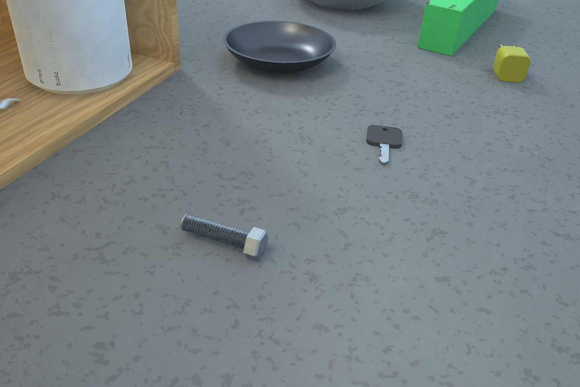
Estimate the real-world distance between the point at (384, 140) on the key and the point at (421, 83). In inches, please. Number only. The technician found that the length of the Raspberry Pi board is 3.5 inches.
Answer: 4.9
